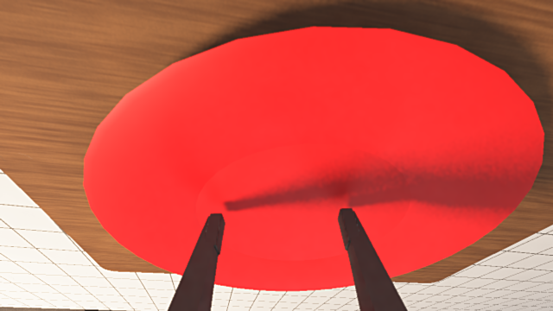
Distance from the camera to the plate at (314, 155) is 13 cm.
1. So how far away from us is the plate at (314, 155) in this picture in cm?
13
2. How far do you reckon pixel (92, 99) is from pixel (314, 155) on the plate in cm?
11.7
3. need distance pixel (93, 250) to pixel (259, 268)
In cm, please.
16.9
